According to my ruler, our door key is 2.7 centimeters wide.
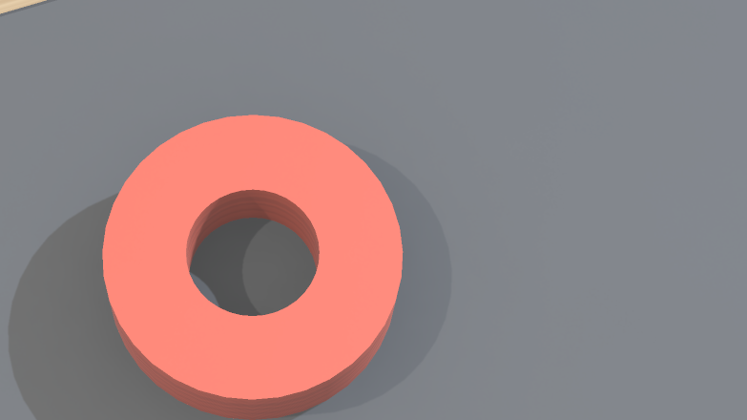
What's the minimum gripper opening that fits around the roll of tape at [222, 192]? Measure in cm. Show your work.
Distance ≈ 39.8 cm
Edge pixels: (110, 303), (398, 230)
Size in the image = √((398 - 110)² + (303 - 230)²) = 297 px
Focal length ≈ 1670 px
Real size = distance · size in the image / focal length = 39.8 · 297 / 1670 = 7.1 cm
